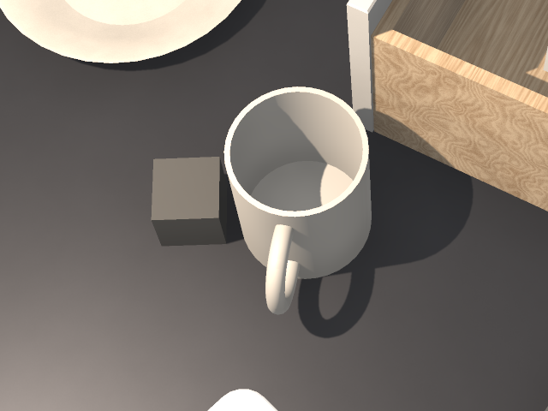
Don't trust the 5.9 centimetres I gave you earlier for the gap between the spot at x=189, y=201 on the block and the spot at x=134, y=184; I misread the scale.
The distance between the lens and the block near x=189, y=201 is 76.6 centimetres.
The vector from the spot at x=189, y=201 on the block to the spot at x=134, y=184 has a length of 6 centimetres.
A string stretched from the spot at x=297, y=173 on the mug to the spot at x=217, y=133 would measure 5.6 centimetres.
